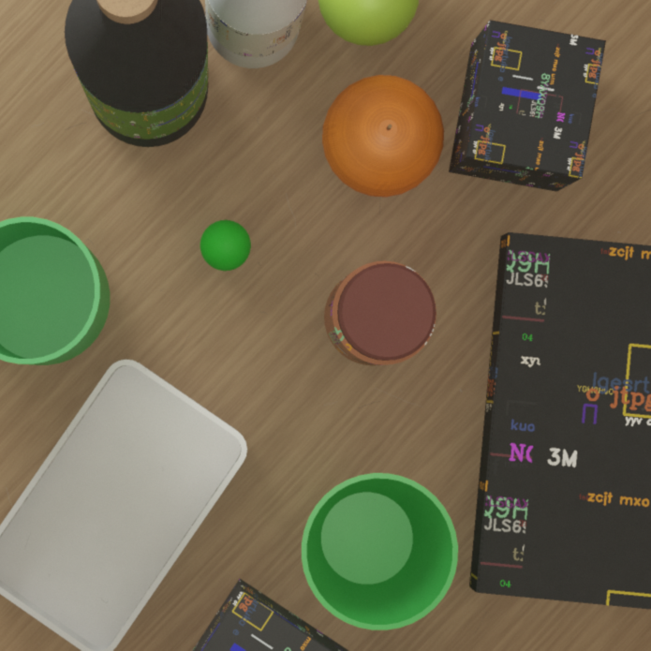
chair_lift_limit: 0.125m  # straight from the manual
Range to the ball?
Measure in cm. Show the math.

Physical span ≈ 3.1 cm
Edges: (200, 245), (250, 245)
Span in the image = 250 − 200 = 50 px
Focal length ≈ 1810 px
Depth = focal length × physical span / span in the image = 1810 × 3.1 / 50 = 112.2 cm
